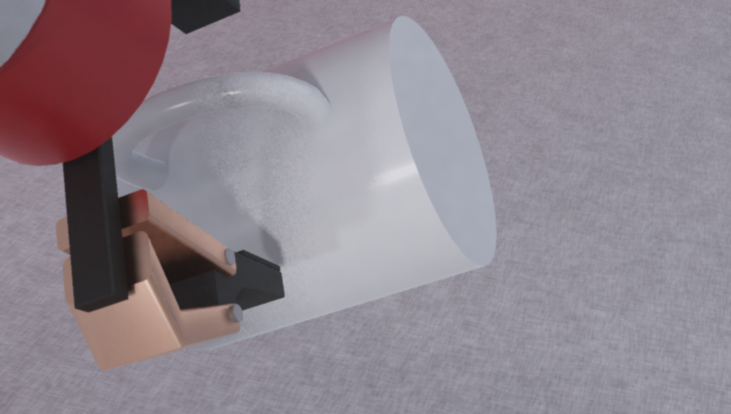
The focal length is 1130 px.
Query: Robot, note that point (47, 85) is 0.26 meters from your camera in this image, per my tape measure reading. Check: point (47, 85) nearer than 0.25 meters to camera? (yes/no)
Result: no
